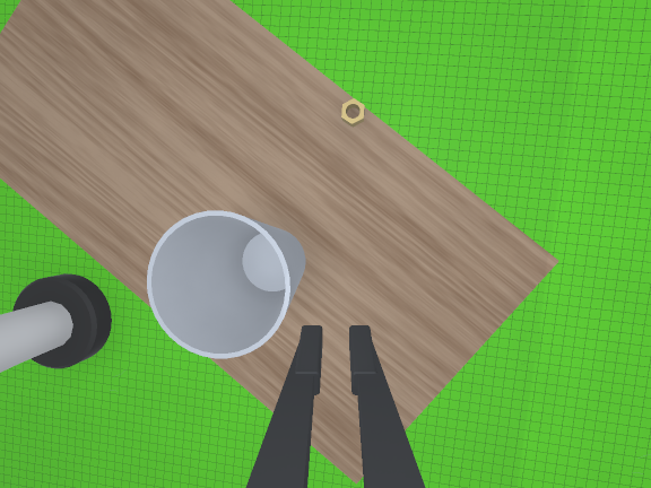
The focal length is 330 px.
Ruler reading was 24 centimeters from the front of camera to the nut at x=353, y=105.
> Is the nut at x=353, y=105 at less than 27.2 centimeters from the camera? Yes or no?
yes
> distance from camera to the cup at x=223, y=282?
23.2 centimeters
